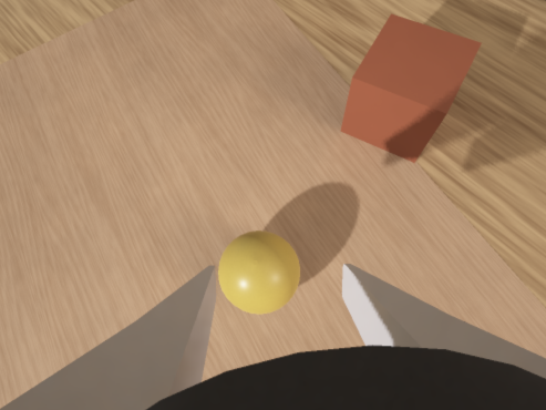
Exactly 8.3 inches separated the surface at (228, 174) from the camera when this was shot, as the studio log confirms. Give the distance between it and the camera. No need to estimate: it's 8.3 inches.
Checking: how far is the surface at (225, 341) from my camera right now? 6.9 inches from the camera.
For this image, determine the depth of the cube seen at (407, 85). 6.7 inches from the camera.
